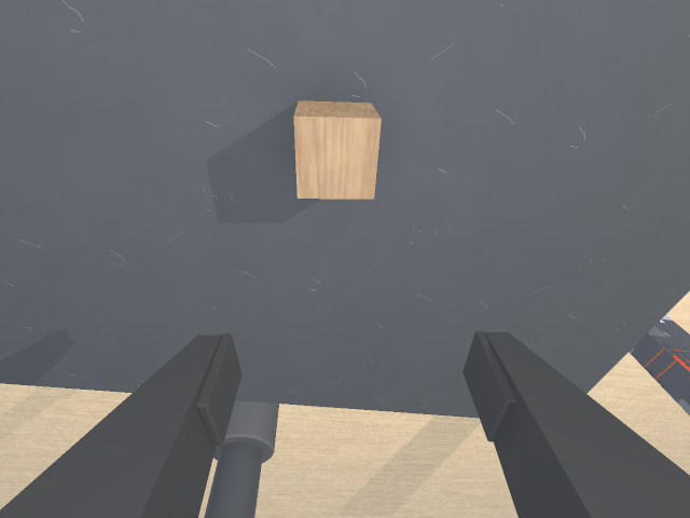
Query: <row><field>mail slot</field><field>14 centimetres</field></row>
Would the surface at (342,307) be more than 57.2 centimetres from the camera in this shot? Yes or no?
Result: no
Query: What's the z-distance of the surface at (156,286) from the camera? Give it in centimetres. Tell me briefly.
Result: Approximately 33.4 centimetres.
